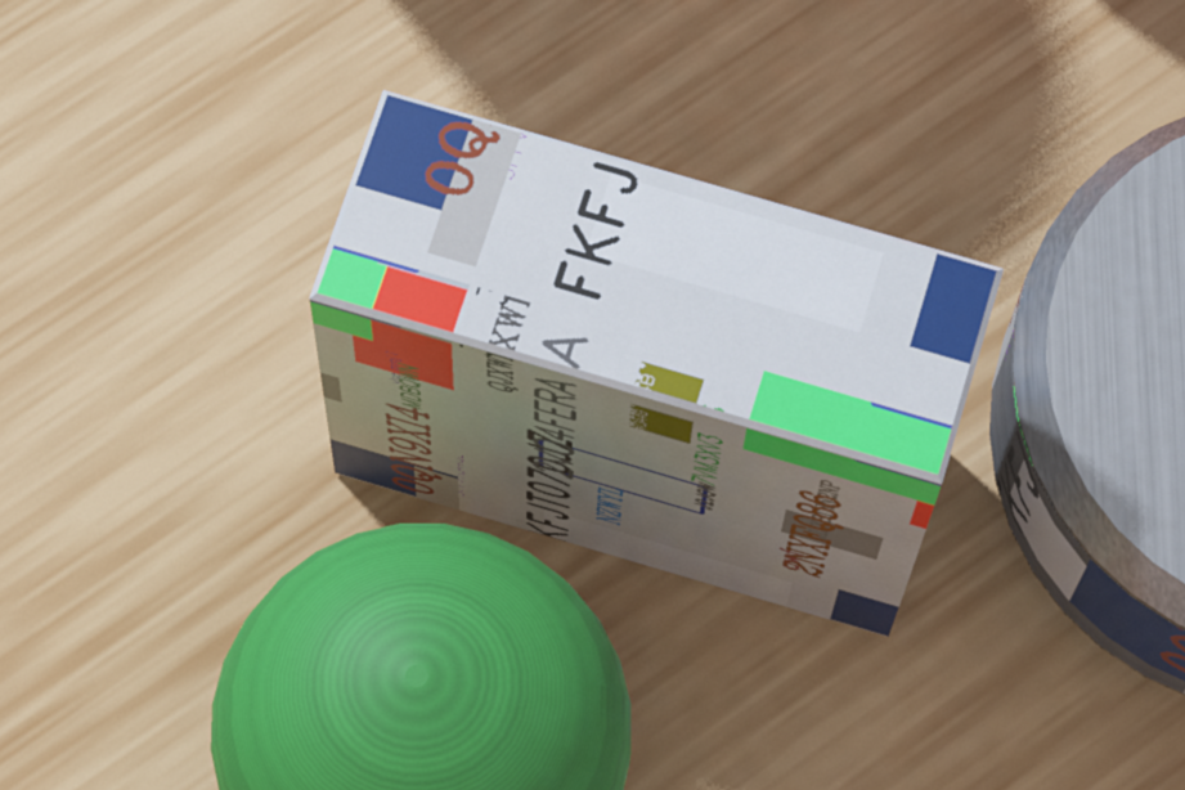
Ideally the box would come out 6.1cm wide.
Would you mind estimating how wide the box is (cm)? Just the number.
8.4
